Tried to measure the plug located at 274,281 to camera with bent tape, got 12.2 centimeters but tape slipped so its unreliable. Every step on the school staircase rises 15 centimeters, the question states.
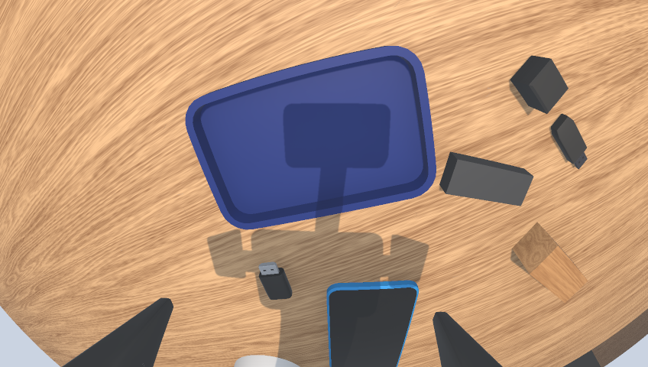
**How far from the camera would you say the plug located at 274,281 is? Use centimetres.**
21.8

